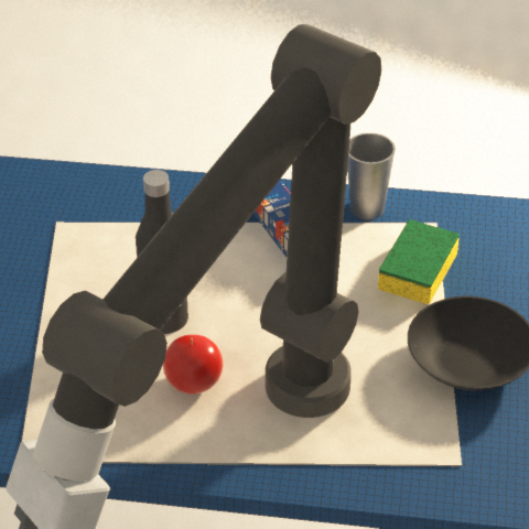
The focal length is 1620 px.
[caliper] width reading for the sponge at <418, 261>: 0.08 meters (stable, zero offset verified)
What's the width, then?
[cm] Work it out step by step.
Real size ≈ 8.0 cm (given)
Answer: 8.0 cm
